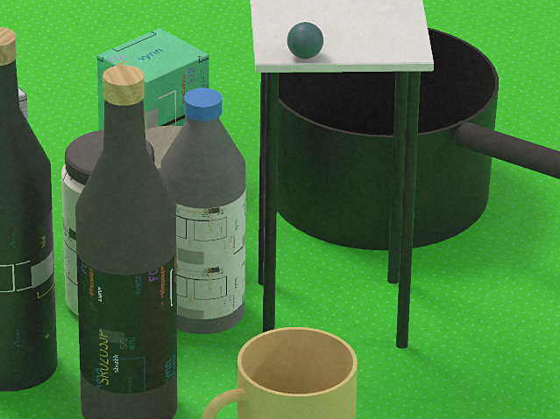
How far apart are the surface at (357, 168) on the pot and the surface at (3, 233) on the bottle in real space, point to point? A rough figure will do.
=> 1 ft.
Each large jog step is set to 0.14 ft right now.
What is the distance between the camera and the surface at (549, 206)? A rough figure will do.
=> 8 ft.
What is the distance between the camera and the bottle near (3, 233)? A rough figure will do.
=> 7 ft.
